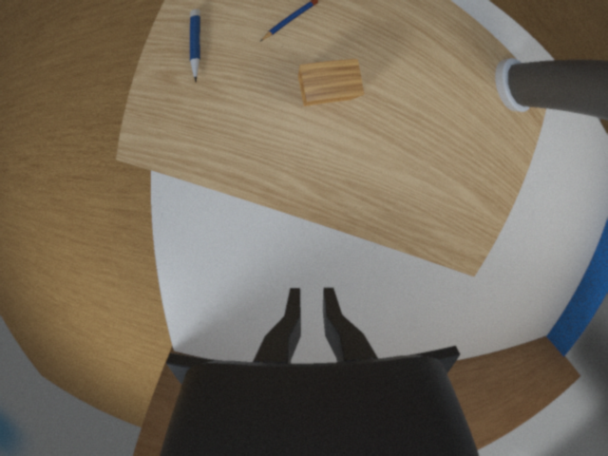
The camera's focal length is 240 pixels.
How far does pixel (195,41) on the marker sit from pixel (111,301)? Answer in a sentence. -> I get 180.8cm.
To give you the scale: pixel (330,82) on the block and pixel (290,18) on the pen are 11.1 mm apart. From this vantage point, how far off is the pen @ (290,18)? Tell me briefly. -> Roughly 21cm from the viewpoint.
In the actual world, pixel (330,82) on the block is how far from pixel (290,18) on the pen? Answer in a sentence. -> It looks closer to 11.1cm, so I'd double-check that 11.1 mm.
